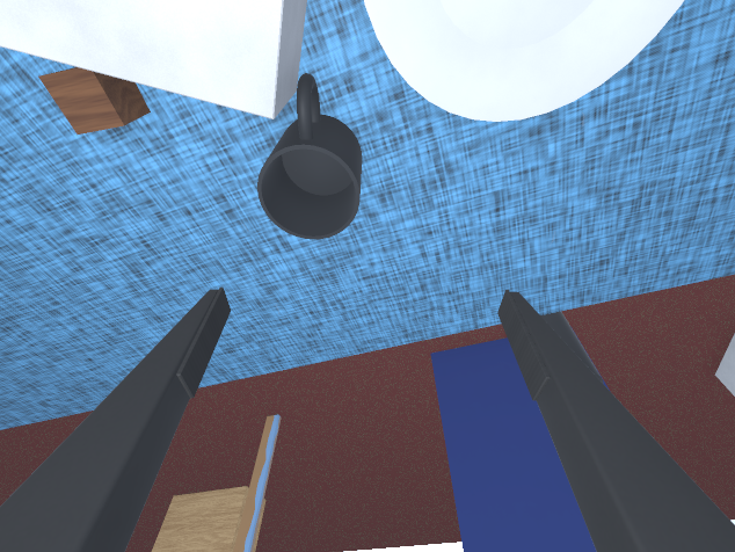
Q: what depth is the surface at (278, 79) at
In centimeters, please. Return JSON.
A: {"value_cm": 20.8}
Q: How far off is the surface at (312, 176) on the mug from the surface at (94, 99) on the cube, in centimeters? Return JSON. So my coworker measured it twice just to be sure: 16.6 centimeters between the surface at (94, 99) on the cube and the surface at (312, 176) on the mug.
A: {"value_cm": 16.6}
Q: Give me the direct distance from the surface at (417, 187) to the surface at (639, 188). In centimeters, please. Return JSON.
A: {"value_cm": 21}
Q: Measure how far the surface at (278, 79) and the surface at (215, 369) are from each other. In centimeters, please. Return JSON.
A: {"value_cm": 43.8}
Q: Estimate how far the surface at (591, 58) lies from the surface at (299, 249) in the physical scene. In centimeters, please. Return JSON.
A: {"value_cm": 29.8}
